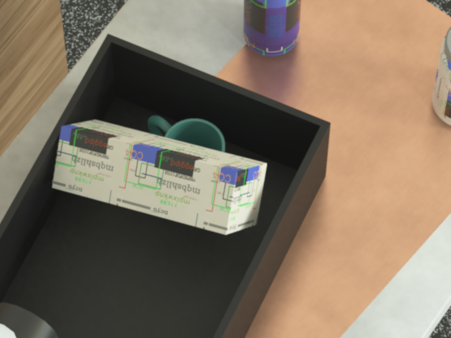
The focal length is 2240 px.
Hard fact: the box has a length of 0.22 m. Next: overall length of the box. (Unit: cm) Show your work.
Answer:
Real size ≈ 22.0 cm (your figure)
Answer: 22.0 cm
